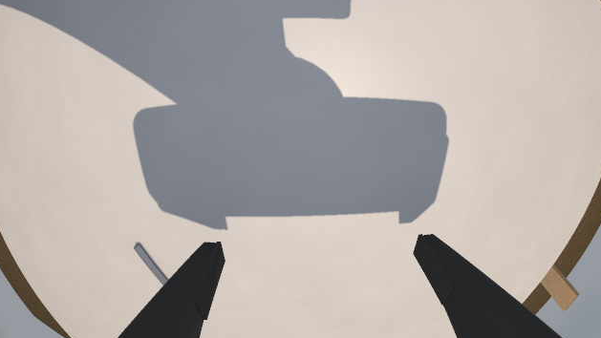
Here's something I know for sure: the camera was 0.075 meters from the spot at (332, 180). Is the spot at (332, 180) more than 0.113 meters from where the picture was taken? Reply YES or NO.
NO
